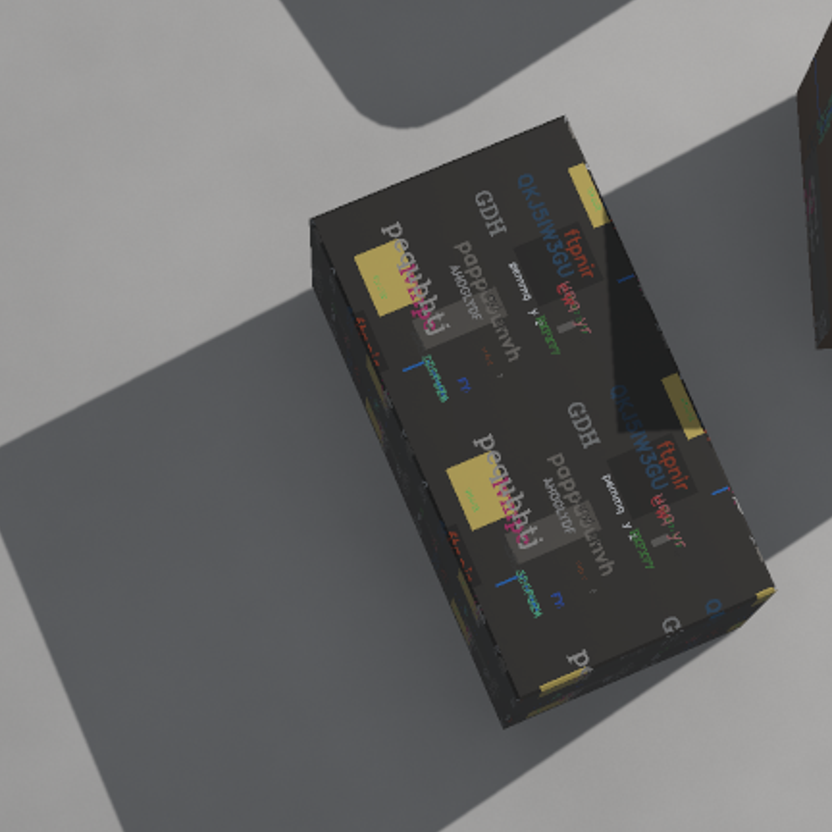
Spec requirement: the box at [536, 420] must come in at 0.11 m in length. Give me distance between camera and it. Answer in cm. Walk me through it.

Physical span ≈ 12.9 cm
Edge pixels: (428, 169), (642, 666)
Span in the image = √((642 − 428)² + (666 − 169)²) = 541 px
Focal length ≈ 3480 px
Distance from the camera = focal length × physical span / span in the image = 3480 × 12.9 / 541 = 83.0 cm
